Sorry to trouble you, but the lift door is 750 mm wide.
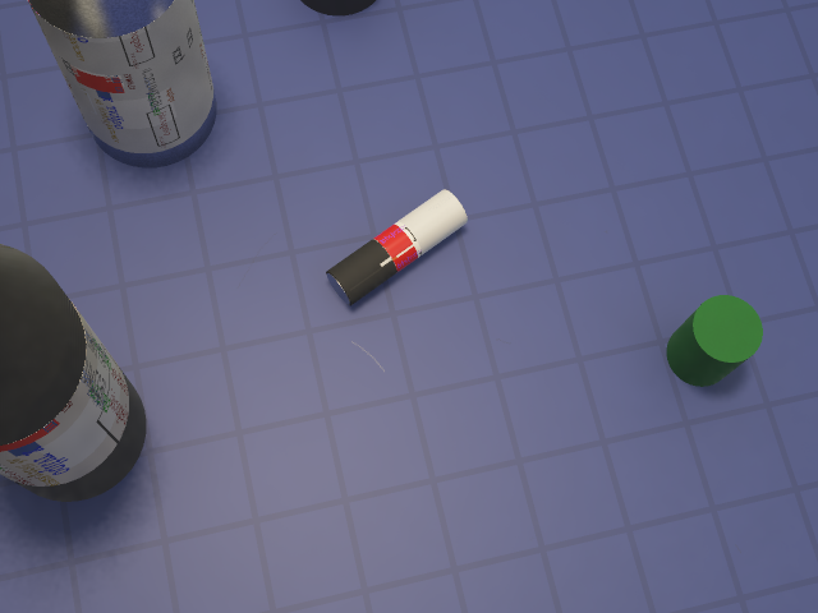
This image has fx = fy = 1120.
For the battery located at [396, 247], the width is 18 mm.
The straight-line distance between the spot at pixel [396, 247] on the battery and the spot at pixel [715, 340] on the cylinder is 138 mm.
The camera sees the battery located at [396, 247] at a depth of 480 mm.
